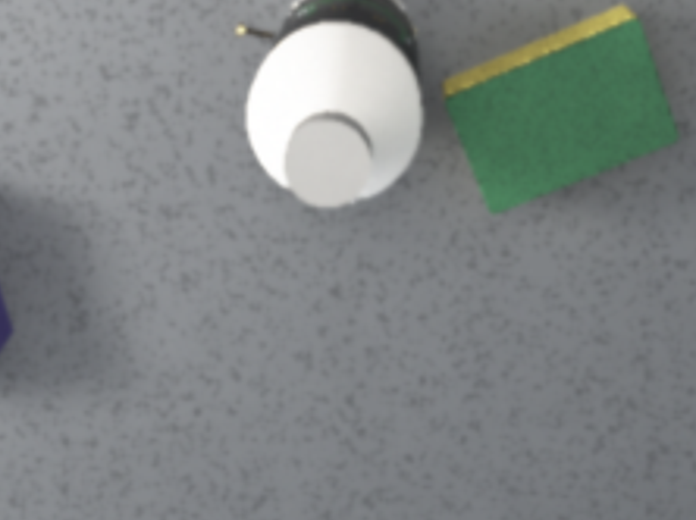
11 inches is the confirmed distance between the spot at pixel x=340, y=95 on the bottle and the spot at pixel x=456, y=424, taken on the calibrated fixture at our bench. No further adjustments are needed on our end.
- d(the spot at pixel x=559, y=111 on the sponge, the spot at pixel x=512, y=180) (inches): 1.5
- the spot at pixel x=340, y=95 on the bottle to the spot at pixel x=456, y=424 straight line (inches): 11
